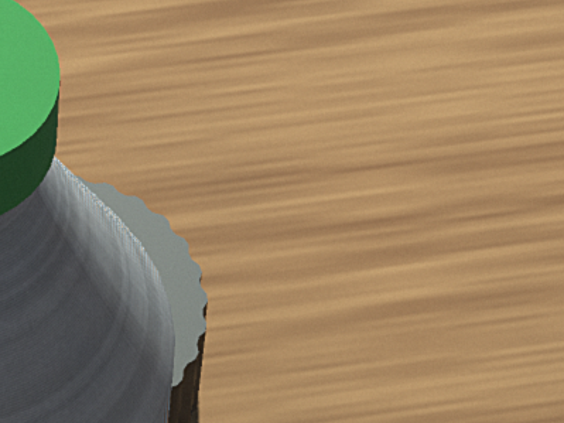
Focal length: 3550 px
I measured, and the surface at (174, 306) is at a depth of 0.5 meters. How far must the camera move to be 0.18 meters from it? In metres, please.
0.32
